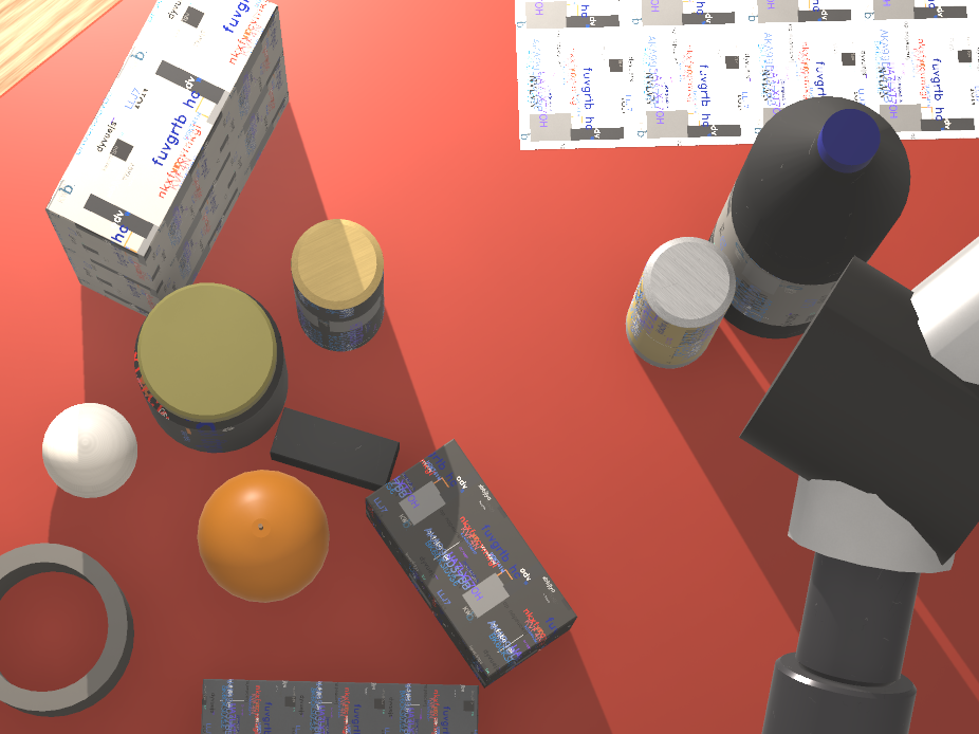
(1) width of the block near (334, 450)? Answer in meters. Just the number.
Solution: 0.03
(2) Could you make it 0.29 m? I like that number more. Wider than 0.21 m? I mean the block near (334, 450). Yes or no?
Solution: No.
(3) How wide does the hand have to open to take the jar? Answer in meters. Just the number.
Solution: 0.08
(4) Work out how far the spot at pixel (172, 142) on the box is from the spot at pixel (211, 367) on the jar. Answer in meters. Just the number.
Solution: 0.14
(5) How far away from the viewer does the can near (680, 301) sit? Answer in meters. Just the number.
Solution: 1.7
